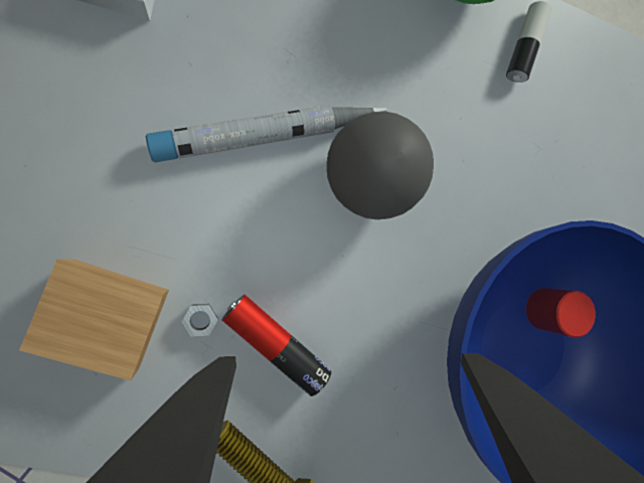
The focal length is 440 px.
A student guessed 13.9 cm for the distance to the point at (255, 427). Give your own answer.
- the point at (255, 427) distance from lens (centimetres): 24.3
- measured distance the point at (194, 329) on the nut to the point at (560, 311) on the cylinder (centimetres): 20.6
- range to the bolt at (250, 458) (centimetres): 22.5
